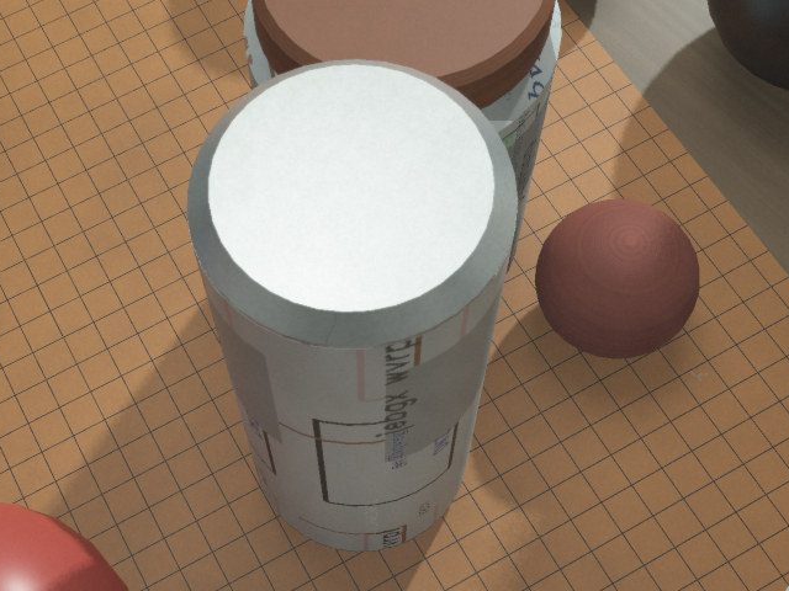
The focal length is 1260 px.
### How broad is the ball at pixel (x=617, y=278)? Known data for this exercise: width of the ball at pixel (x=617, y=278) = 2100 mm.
It looks closer to 38 mm, so I'd double-check that 2100 mm.

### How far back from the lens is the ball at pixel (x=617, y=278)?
Approximately 294 mm

